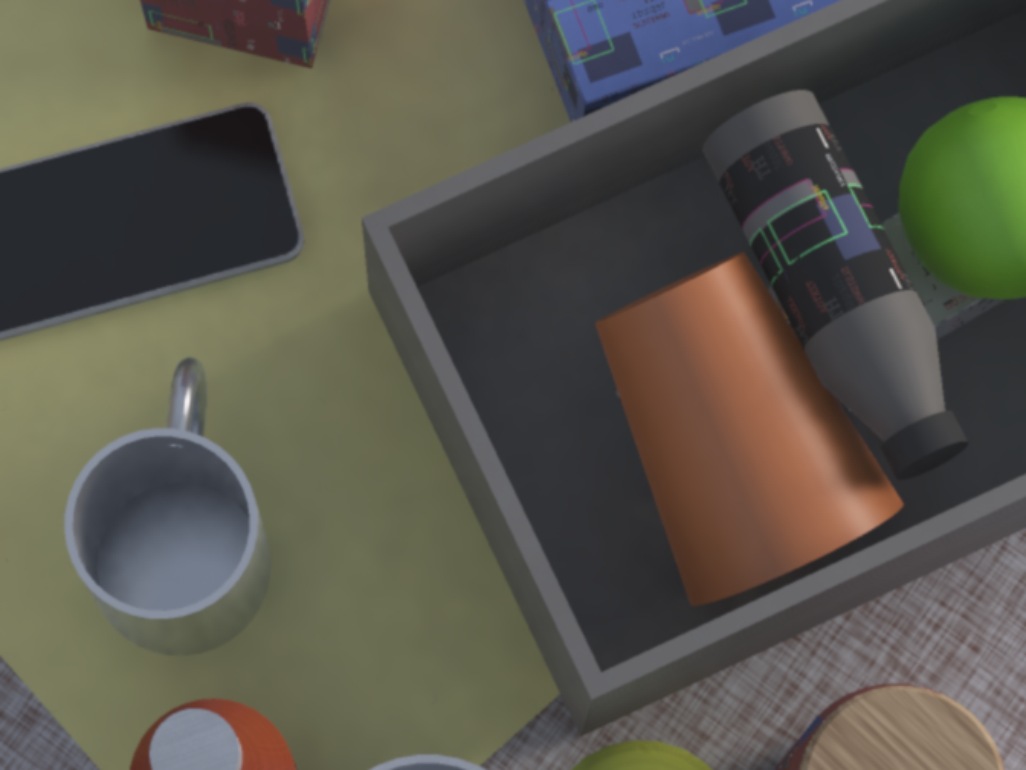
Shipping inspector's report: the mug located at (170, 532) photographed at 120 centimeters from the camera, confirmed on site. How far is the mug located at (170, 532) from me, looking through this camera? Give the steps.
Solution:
Distance = 120.0 cm, as given
So the depth is 120.0 cm.
